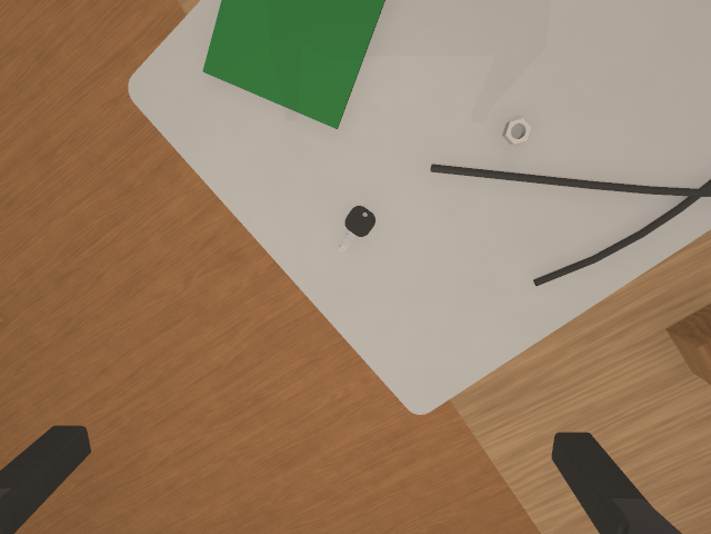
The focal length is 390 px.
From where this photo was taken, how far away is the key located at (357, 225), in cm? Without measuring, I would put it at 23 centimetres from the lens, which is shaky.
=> 31.2
